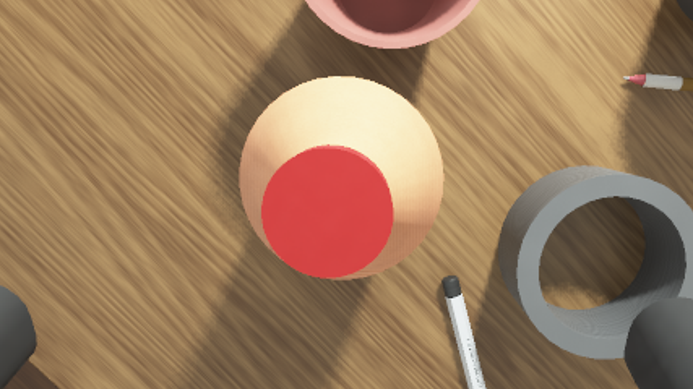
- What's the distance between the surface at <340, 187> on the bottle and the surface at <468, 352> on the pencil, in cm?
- 24.9 cm
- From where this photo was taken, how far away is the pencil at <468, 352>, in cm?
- 35.6 cm
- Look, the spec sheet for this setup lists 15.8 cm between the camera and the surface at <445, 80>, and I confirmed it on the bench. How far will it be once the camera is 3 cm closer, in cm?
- 12.8 cm
